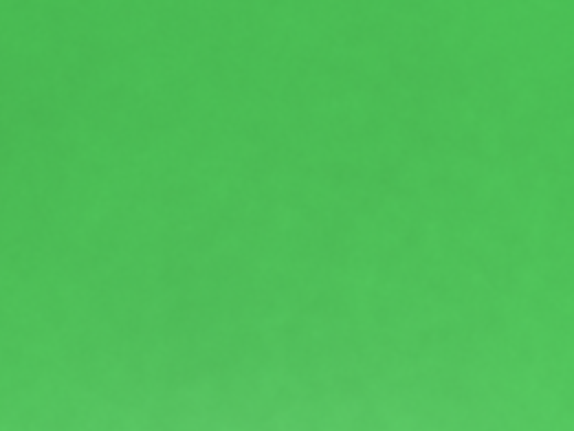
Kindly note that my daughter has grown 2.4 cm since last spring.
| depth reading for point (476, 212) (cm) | 18 |
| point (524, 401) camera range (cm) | 18 |
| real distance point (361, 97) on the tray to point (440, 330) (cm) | 4 |
